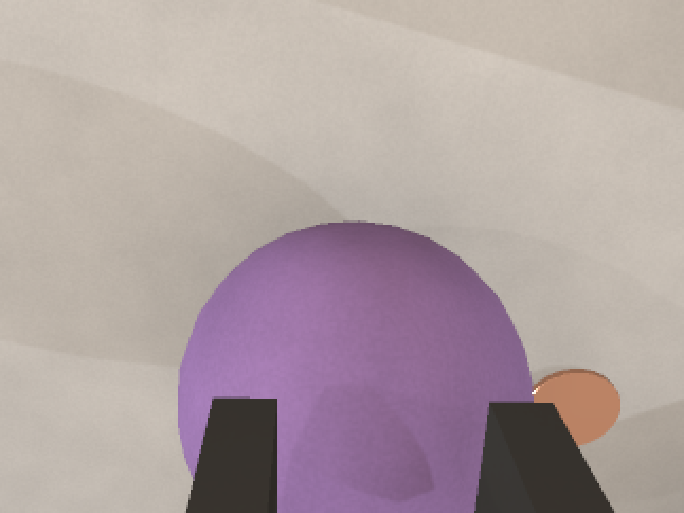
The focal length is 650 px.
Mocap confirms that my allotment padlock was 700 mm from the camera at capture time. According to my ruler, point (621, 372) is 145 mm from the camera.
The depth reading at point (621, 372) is 145 mm.
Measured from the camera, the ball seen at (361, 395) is 82 mm away.
